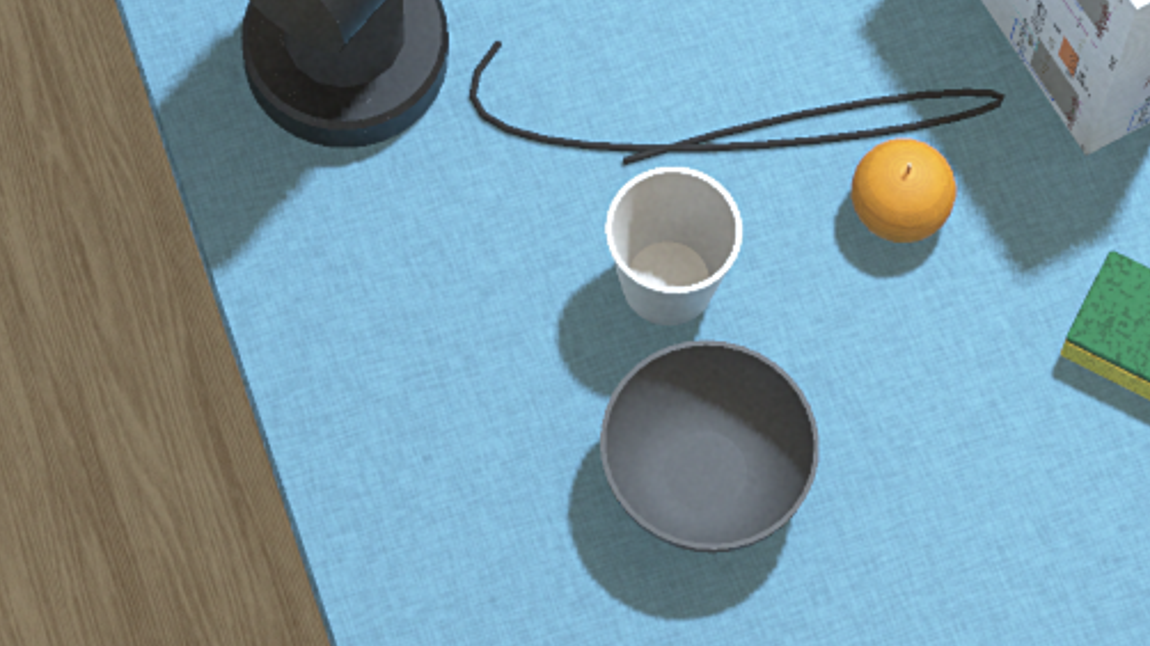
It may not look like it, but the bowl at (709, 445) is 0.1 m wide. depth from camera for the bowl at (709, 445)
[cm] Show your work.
Physical size ≈ 10.0 cm (your figure)
Edges: (633, 369), (785, 522)
Size in pixels = √((785 - 633)² + (522 - 369)²) = 216 px
Focal length ≈ 3890 px
Distance = focal length × physical size / size in pixels = 3890 × 10.0 / 216 = 180.1 cm
